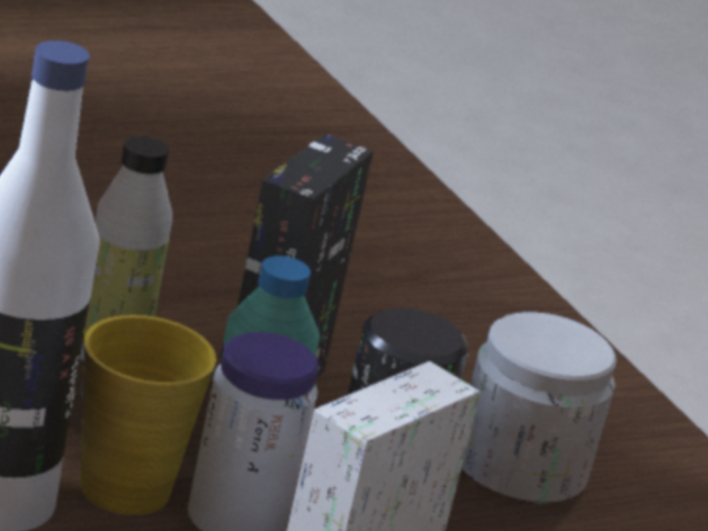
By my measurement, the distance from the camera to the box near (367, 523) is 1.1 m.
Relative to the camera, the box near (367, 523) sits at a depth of 1.1 m.
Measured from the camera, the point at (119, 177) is 1.3 m away.
